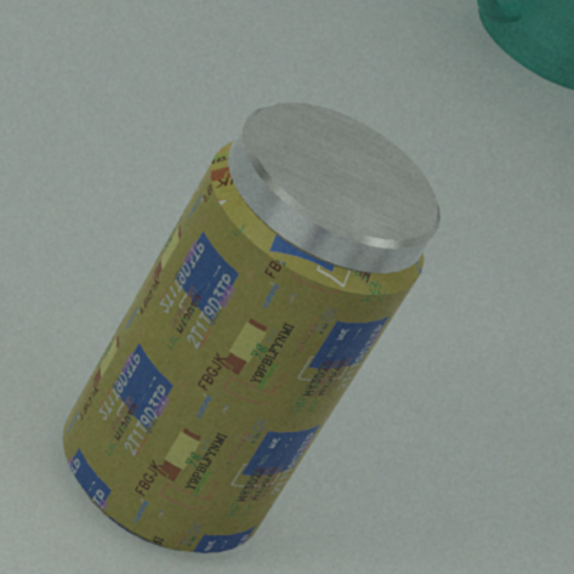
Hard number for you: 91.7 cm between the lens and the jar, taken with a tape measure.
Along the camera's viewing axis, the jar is 91.7 cm out.
